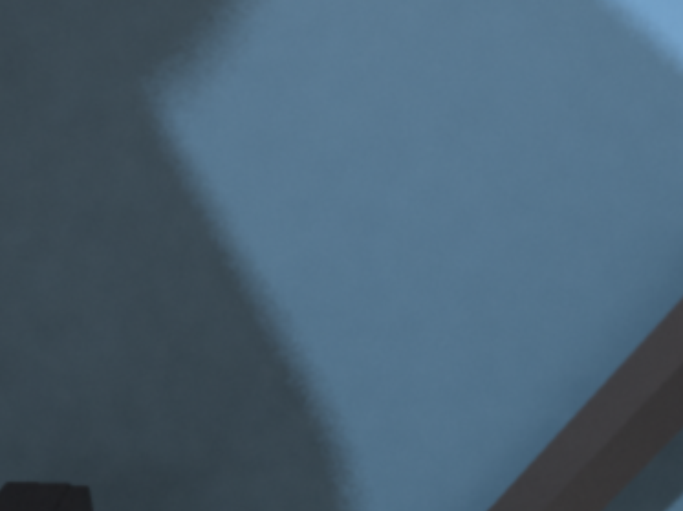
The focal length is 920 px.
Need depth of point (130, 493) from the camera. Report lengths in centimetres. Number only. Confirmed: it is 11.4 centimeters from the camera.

11.4

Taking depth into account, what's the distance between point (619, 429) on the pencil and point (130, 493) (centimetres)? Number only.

6

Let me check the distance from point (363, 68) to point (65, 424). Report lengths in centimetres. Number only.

5.6

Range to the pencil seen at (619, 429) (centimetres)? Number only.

9.4

